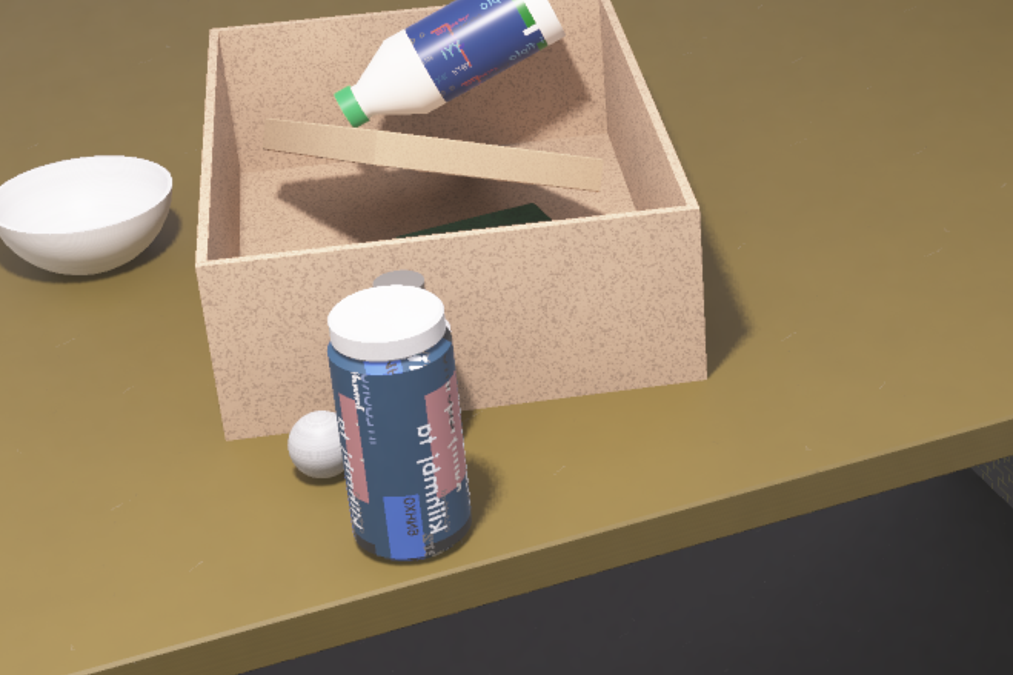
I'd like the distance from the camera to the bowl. 1540mm
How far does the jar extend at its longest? 152mm
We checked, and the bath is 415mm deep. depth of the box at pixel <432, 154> 1366mm
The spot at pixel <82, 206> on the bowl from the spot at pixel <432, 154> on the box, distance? 331mm
